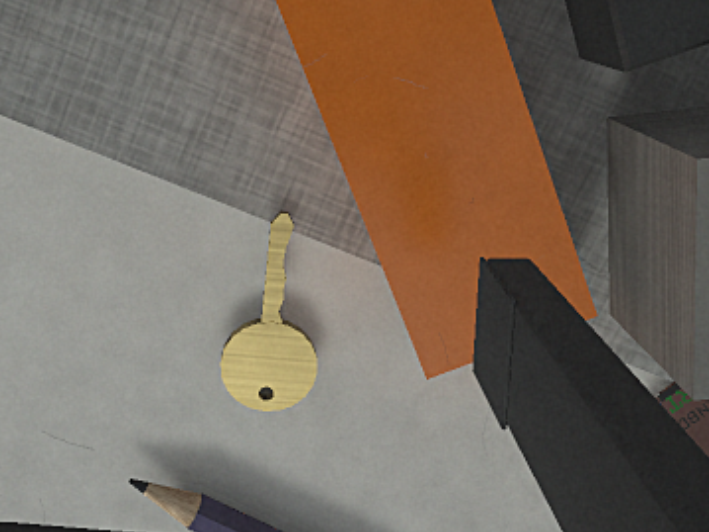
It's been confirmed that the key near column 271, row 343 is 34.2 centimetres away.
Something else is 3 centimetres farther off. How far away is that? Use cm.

37.2 centimetres.

